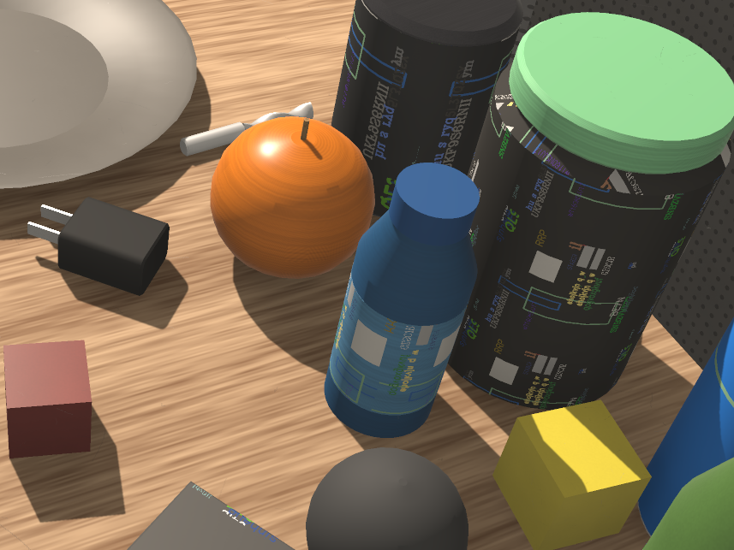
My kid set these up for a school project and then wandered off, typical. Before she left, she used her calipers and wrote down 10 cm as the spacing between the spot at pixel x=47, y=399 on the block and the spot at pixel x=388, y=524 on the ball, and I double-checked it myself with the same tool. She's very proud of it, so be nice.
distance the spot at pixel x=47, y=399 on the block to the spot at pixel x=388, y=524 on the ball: 10 cm
